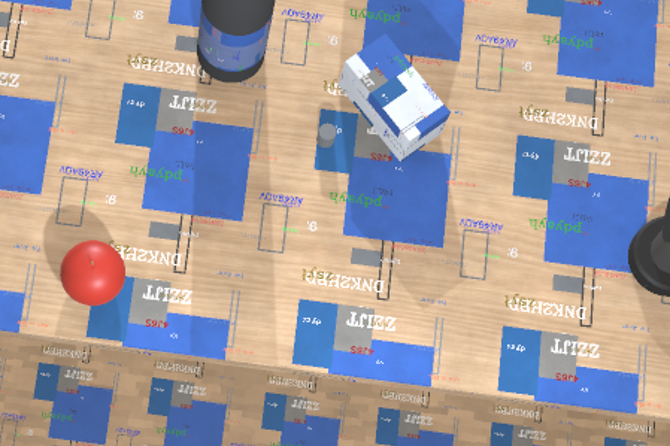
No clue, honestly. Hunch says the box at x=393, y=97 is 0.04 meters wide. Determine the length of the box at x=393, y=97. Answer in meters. Approximately 0.14 meters
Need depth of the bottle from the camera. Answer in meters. Approximately 2.21 meters
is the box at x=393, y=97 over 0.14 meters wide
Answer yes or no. No
